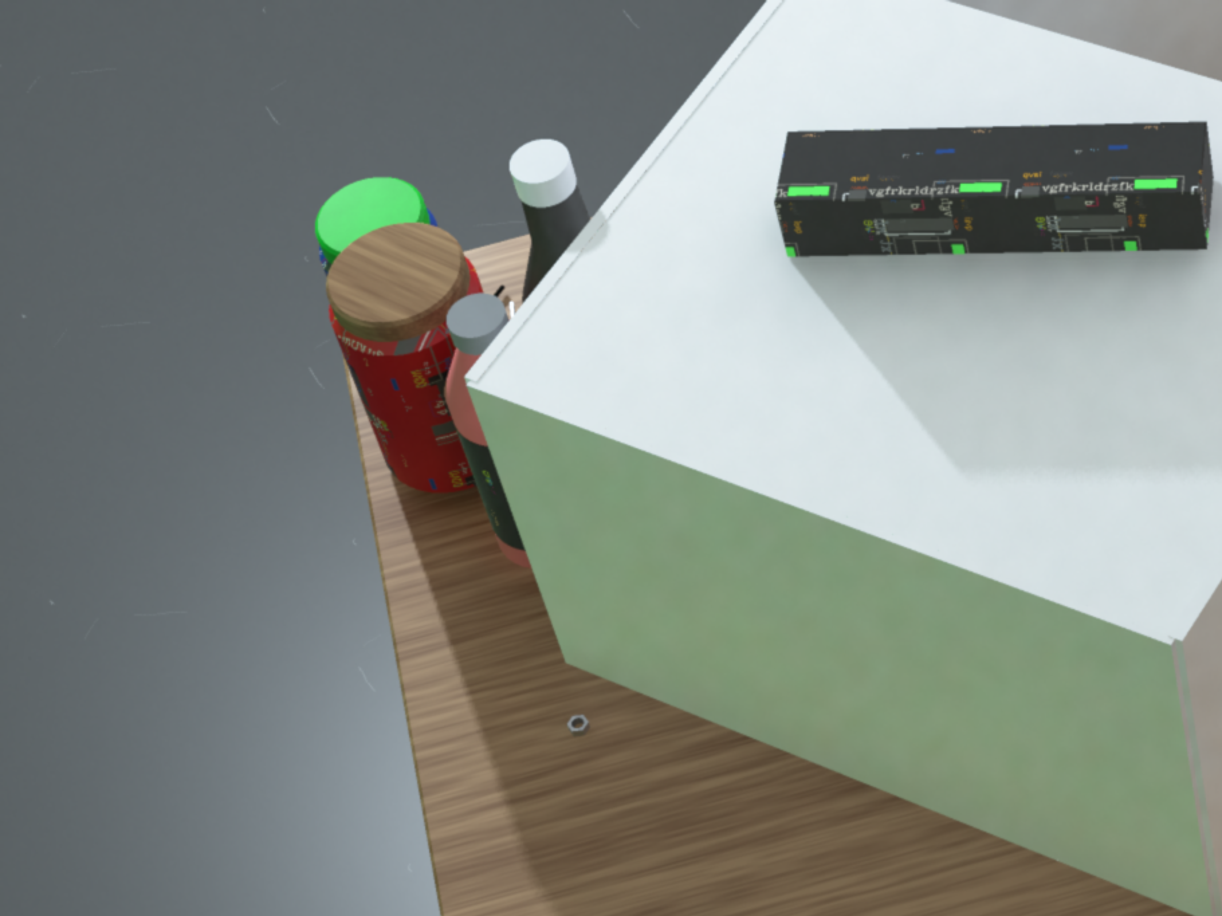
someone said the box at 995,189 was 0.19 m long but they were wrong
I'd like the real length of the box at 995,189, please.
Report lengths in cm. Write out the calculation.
Distance ≈ 175.6 cm
Edge pixels: (775, 195), (1211, 185)
Span in the image = √((1211 - 775)² + (195 - 185)²) = 436 px
Focal length ≈ 3770 px
Physical span = distance × span in the image / focal length = 175.6 × 436 / 3770 = 20.3 cm
